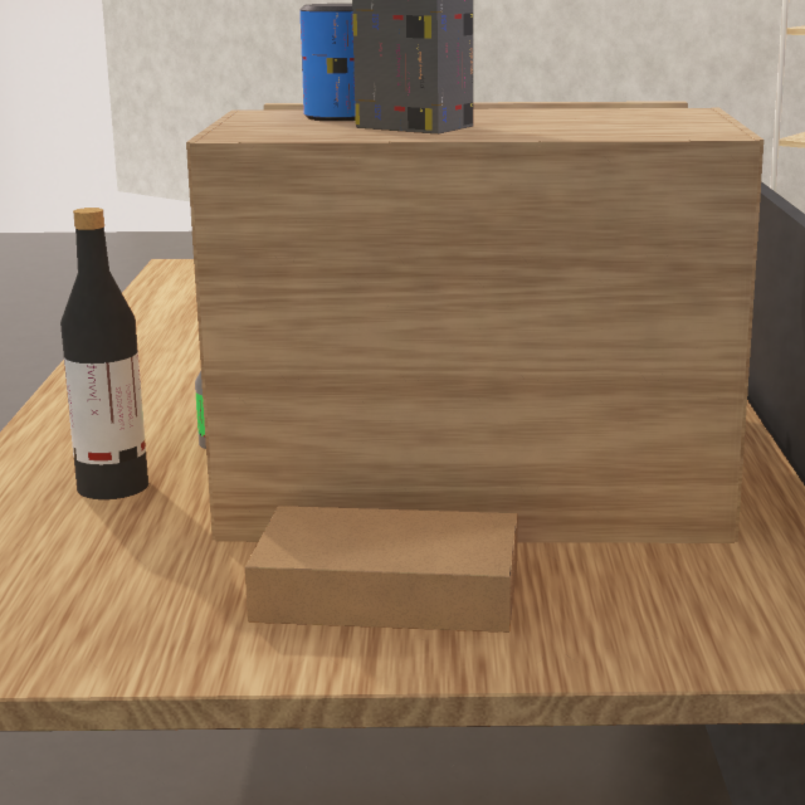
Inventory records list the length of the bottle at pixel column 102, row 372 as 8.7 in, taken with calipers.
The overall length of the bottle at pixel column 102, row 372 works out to 8.7 in.
